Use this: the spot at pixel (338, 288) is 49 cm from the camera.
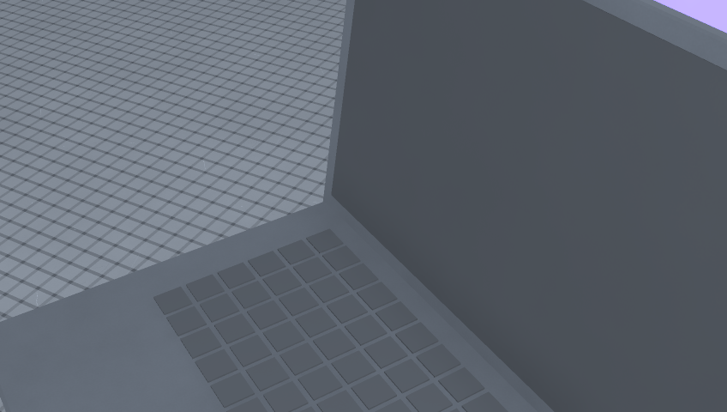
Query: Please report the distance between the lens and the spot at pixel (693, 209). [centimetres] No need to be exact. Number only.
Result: 32
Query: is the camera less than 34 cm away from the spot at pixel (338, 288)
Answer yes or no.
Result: No
